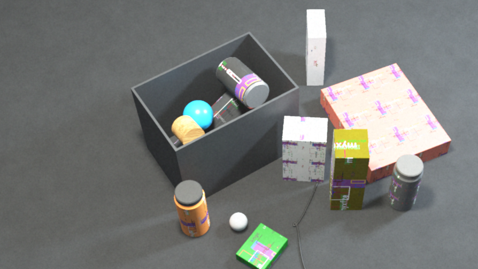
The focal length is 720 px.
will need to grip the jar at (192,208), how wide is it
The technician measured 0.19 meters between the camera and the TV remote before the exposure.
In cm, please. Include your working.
Depth ≈ 149.8 cm
Edge pixels: (177, 212), (206, 204)
Size in pixels = √((206 - 177)² + (212 - 204)²) = 30 px
Real size = depth · size in pixels / focal length = 149.8 · 30 / 720 = 6.2 cm
